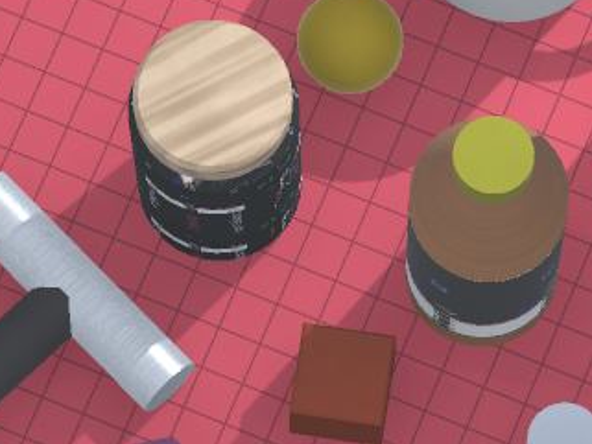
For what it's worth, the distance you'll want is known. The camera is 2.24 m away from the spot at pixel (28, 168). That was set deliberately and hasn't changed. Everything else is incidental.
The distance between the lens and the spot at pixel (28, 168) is 2.24 m.
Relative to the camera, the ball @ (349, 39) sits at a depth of 2.2 m.
